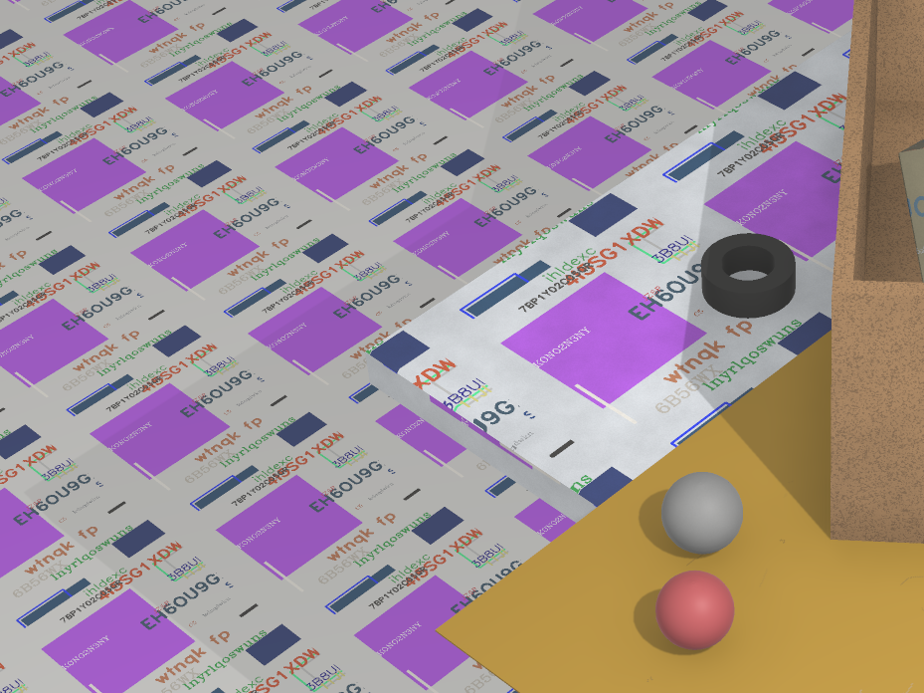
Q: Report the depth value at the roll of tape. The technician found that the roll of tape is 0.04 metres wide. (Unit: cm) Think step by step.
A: Real size ≈ 4.0 cm (given)
Edges: (701, 275), (795, 275)
Apparent size = 795 - 701 = 94 px
Focal length ≈ 2450 px
Depth = focal length * real size / apparent size = 2450 * 4.0 / 94 = 104.3 cm
